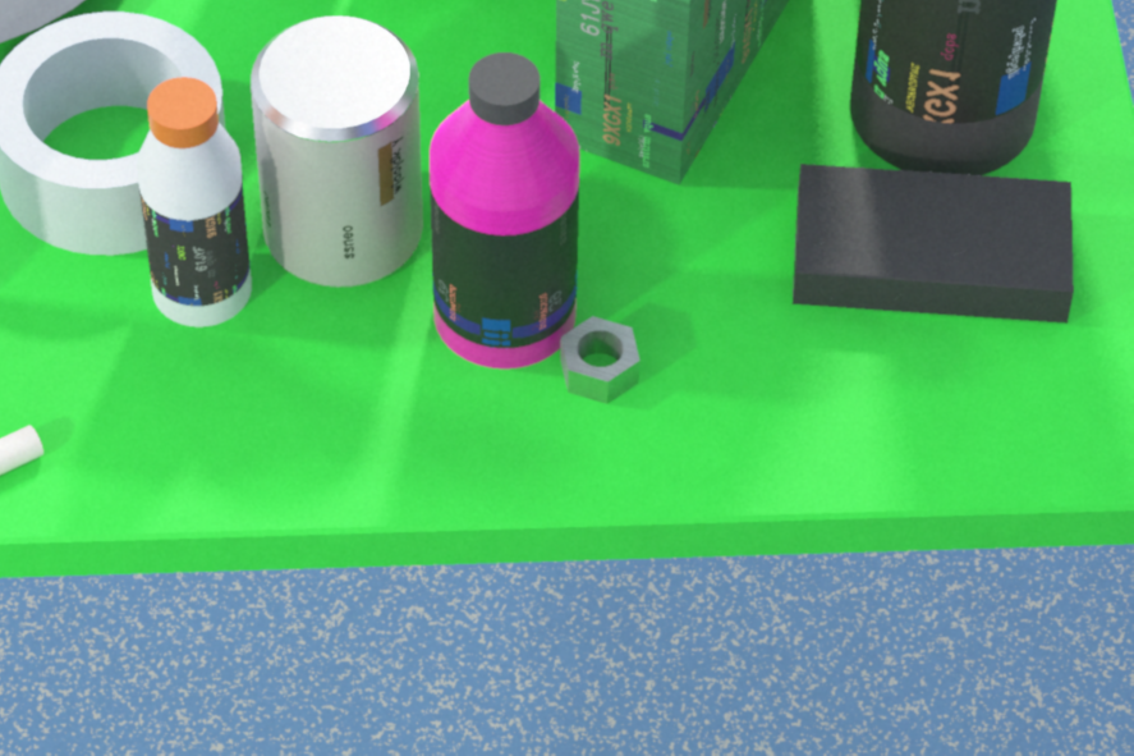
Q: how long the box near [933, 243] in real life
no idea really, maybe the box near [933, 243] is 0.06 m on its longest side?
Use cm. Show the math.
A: Depth: about 157.7 cm
Edge pixels: (796, 234), (1071, 252)
Size in pixels = sqrt((1071 - 796)^2 + (252 - 234)^2) = 276 px
Focal length: about 3500 px
True size = depth * size in pixels / focal length = 157.7 * 276 / 3500 = 12.4 cm
